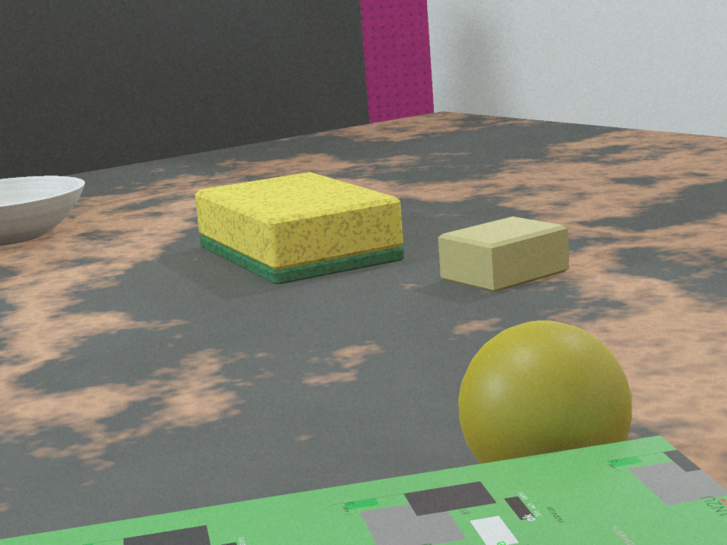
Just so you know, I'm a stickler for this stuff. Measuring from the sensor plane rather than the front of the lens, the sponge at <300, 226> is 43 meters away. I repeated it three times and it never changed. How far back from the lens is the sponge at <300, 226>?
43 meters can't be right. It looks like about 0.542 meters.

